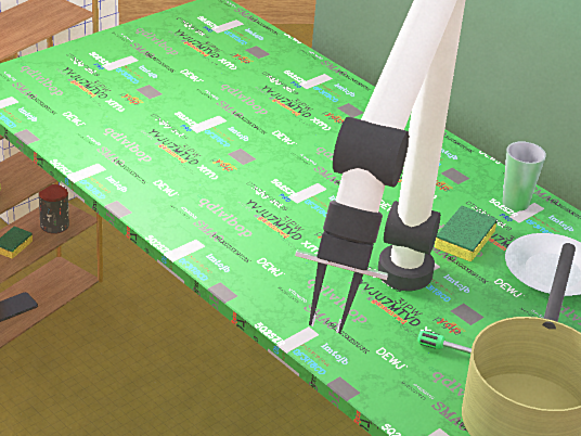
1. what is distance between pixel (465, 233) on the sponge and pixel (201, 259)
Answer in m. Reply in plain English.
Roughly 0.46 m in a straight line.
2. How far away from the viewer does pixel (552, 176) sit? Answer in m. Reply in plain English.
Maybe 2.86 m.
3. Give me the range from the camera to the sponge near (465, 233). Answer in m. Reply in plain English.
2.26 m from the camera.
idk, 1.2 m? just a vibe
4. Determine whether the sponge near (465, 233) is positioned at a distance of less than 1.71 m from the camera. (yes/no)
No.
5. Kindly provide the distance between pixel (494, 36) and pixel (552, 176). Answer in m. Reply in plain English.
It's about 0.33 m.
